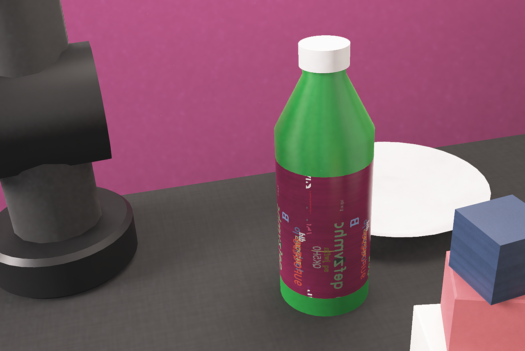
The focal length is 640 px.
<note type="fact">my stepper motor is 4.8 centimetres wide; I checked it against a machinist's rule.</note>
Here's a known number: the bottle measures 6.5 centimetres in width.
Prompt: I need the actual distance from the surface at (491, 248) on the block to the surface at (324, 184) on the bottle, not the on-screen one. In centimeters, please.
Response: 16.2

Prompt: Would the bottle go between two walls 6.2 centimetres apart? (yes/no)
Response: No

